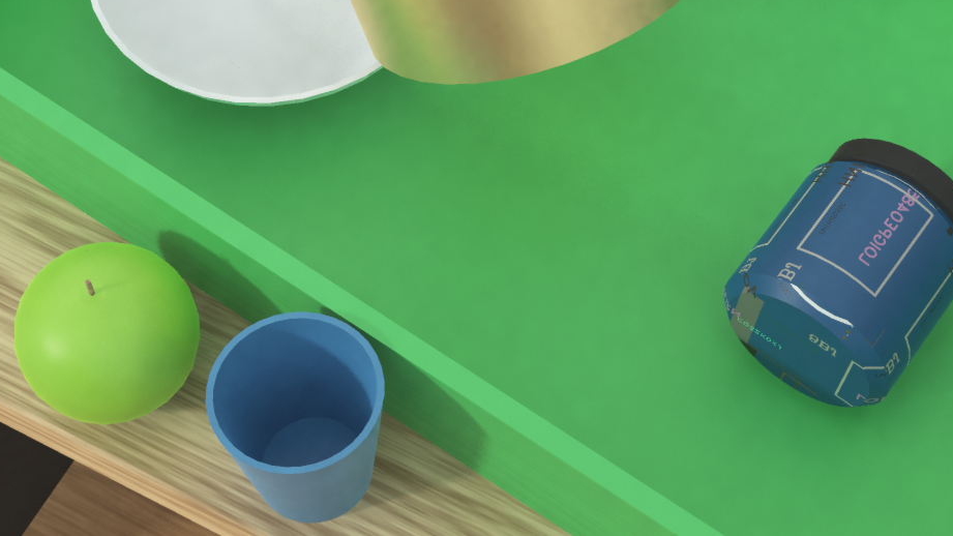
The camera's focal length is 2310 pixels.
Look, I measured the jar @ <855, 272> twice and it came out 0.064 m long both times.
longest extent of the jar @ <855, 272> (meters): 0.064
